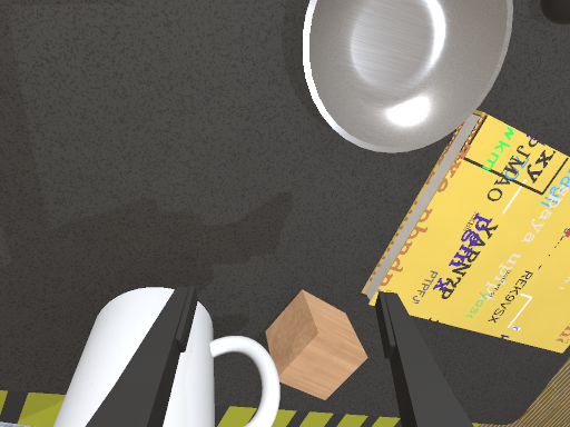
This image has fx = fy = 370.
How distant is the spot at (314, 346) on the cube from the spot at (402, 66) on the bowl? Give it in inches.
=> Estimated: 6.6 inches.
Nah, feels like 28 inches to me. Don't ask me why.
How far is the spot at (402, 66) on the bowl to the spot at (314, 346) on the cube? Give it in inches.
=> Estimated: 6.6 inches.
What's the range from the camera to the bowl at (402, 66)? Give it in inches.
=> That's 7.8 inches.
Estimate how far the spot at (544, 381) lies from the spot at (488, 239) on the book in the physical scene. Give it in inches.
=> My estimate is 8.6 inches.
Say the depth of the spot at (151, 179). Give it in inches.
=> It's 8 inches away.
